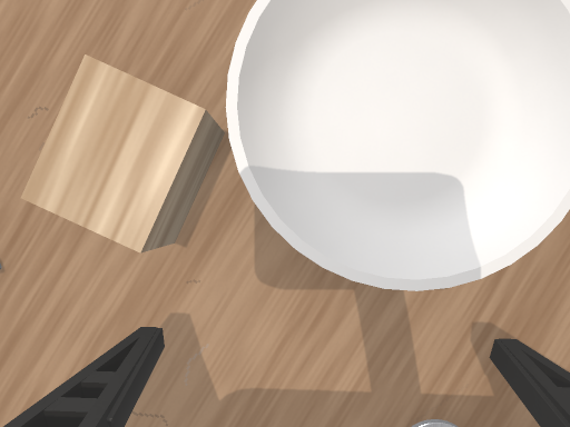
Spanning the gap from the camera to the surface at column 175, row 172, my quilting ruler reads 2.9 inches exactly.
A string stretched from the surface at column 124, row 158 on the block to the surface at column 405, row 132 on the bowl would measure 2.8 inches.
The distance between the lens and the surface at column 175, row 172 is 2.9 inches.
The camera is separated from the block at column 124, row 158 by 2.9 inches.
